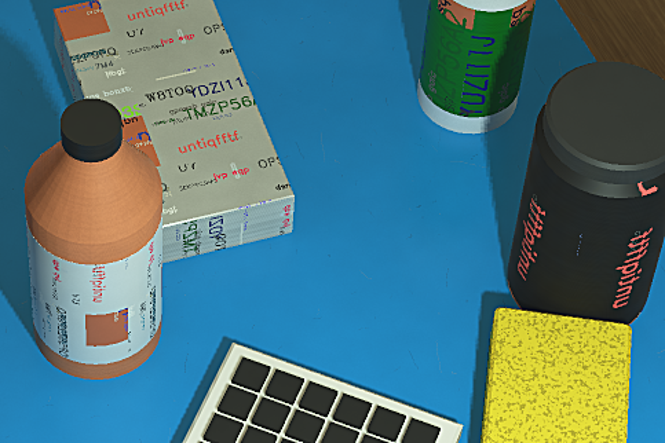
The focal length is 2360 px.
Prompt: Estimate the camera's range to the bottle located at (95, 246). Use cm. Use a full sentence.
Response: The camera is separated from the bottle located at (95, 246) by 116.9 centimeters.

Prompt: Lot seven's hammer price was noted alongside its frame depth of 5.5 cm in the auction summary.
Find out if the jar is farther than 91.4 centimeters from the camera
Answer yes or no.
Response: yes

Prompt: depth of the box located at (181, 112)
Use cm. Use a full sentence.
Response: In camera coordinates, the box located at (181, 112) has a depth of 133.5 centimeters.

